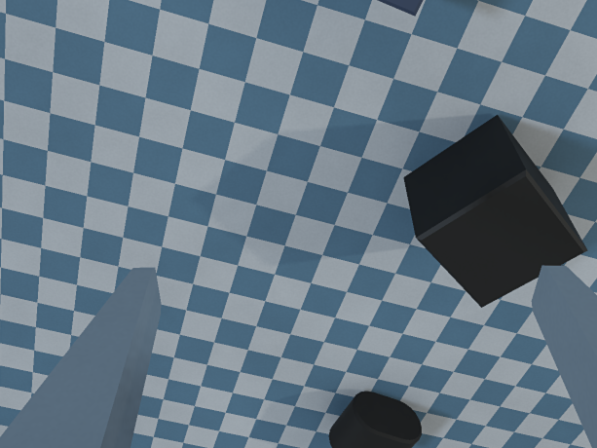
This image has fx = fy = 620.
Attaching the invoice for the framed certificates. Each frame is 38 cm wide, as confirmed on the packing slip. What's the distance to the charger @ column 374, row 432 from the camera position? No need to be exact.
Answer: 27 cm.
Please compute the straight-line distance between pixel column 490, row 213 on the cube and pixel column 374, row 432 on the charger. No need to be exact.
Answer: 13 cm.
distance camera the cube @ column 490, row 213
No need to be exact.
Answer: 18 cm.
